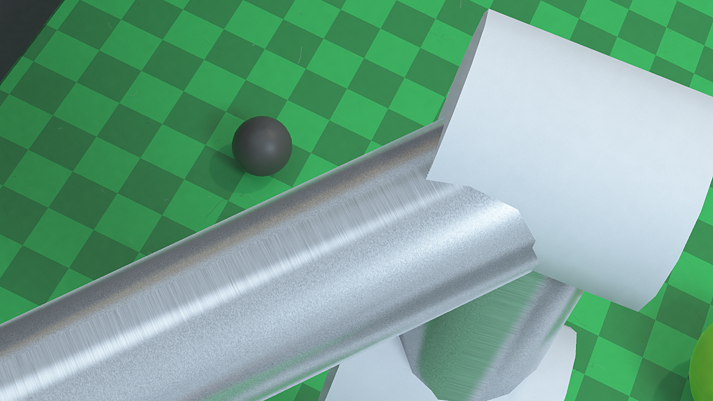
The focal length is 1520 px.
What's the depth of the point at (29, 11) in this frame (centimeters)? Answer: The depth is 100.7 cm.
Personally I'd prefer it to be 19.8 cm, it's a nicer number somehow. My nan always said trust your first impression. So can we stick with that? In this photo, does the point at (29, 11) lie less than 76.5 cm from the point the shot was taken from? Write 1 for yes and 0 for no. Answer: 0
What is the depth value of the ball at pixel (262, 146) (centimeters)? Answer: Roughly 85.3 cm from the viewpoint.
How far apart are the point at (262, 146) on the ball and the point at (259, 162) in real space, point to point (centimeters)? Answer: roughly 1 cm
